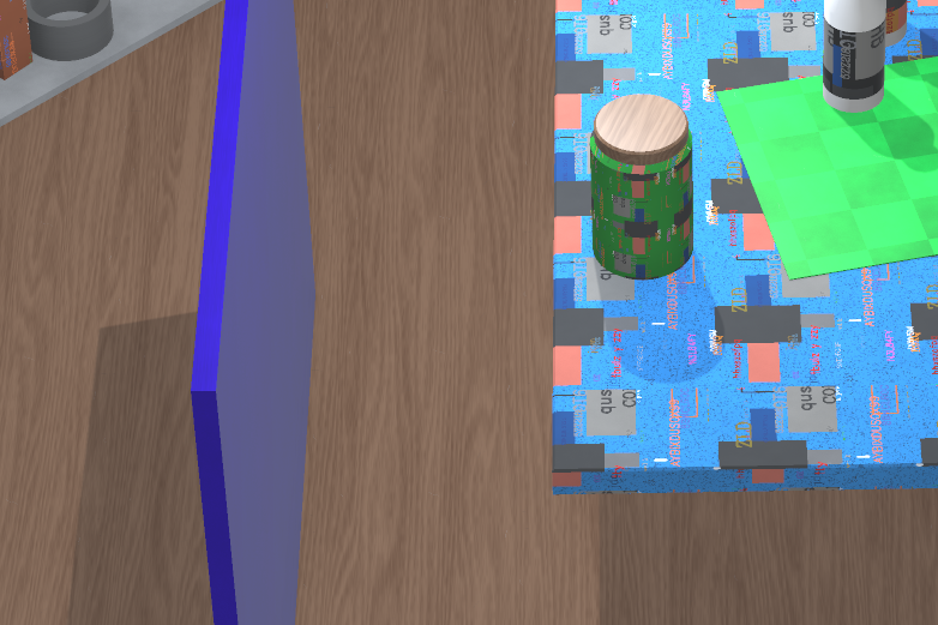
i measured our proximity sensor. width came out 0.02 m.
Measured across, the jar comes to 0.08 m.
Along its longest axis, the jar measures 0.16 m.
